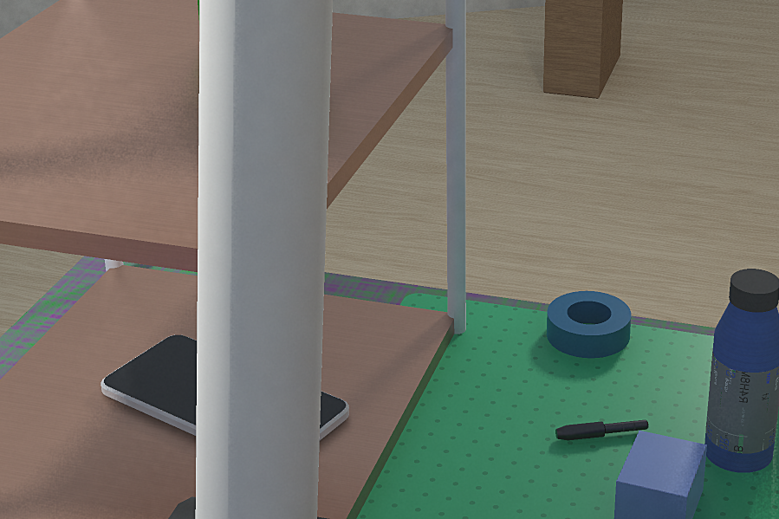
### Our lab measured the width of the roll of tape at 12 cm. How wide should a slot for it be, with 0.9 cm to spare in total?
12.9 cm

